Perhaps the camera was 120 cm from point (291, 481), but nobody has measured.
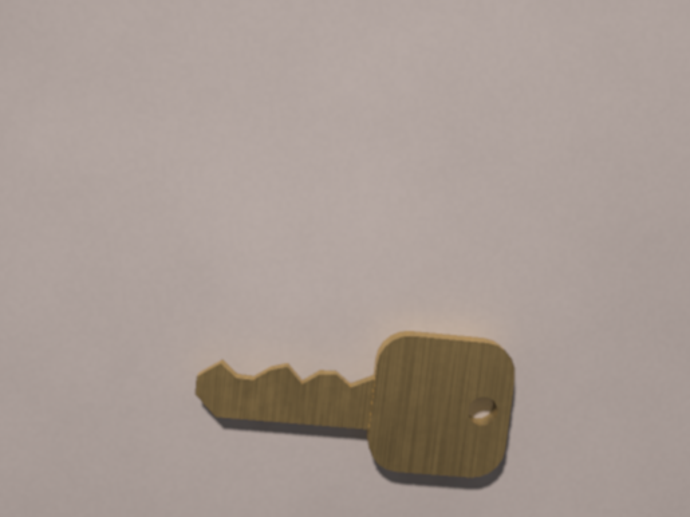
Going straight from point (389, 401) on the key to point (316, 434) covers 1.2 cm.
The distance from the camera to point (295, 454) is 11.3 cm.
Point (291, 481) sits 11.4 cm from the camera.
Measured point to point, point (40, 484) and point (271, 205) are 4.9 cm apart.
